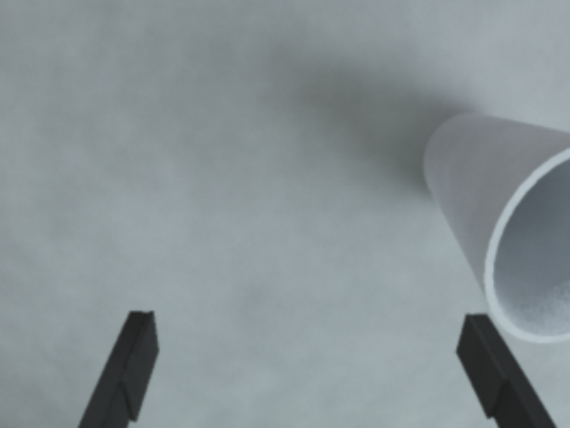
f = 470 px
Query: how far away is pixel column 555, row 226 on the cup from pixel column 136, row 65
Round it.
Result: 0.21 m
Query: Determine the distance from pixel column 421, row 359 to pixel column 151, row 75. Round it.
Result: 0.23 m
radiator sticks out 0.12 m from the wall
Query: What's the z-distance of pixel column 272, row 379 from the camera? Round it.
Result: 0.28 m
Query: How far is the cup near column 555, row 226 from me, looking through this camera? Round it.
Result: 0.19 m
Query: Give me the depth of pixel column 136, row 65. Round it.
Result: 0.21 m
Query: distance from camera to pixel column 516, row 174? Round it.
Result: 0.13 m
